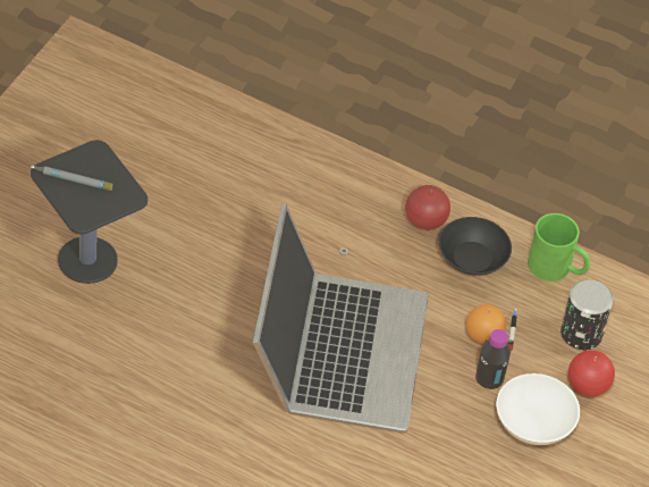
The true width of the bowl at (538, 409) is 0.14 m.
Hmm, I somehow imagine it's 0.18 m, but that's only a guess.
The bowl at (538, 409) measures 0.14 m across.
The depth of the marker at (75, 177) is 4.16 m.
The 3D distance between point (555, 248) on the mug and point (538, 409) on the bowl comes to 0.3 m.
